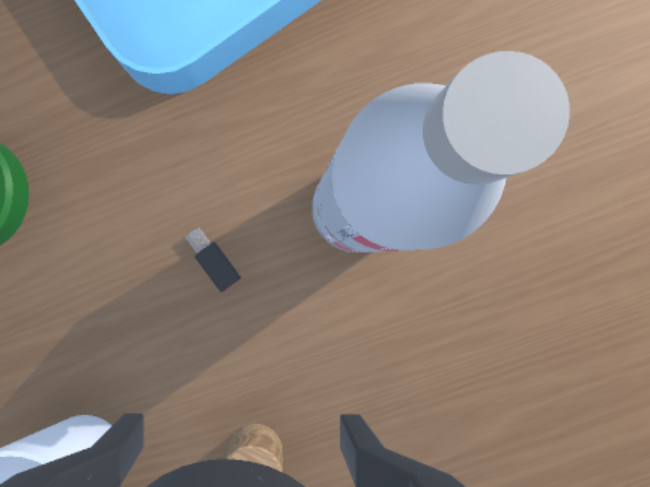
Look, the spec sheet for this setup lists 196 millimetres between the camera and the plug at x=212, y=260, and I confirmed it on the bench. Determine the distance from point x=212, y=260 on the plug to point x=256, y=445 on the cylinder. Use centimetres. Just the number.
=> 9.7
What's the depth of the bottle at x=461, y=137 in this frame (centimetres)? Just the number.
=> 7.7
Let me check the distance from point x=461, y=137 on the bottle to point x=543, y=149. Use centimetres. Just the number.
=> 1.5
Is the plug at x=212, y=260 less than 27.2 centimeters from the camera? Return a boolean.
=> True
